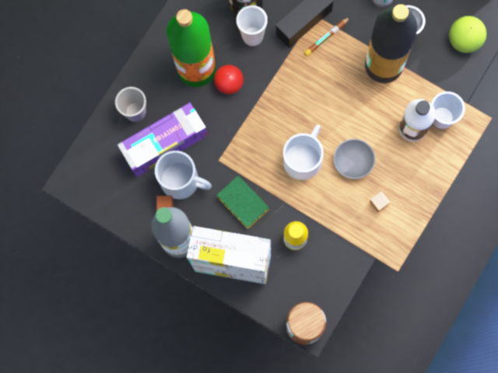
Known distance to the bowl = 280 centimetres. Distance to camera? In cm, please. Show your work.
Distance from the camera = 280.0 cm (given)
There's nothing to calculate: the depth is 280.0 cm.
